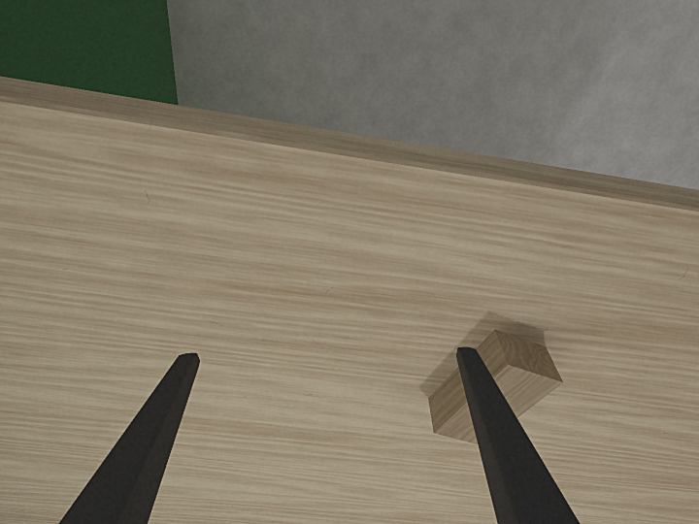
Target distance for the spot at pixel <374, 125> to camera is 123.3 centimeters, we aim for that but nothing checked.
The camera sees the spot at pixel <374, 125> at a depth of 106.6 centimeters.
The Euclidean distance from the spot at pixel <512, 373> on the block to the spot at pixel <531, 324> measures 3.8 centimeters.
